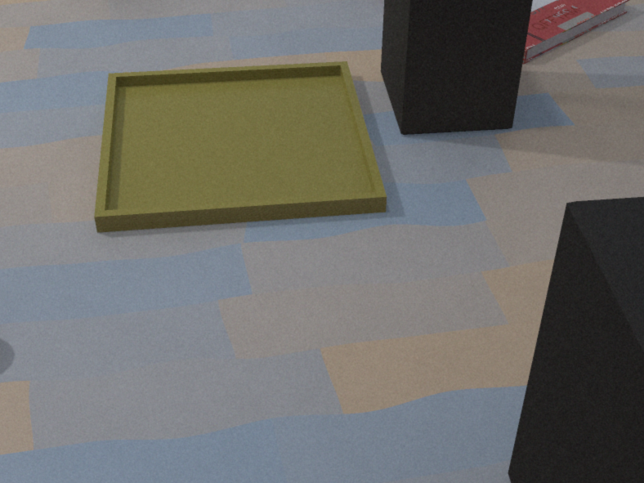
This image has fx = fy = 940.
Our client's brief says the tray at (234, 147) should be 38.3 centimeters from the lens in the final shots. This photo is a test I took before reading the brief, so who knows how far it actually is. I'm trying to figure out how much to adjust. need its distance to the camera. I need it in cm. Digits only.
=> 54.8
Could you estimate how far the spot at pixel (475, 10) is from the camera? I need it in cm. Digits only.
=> 51.6
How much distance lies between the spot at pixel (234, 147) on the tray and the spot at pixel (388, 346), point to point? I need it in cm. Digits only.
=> 17.7
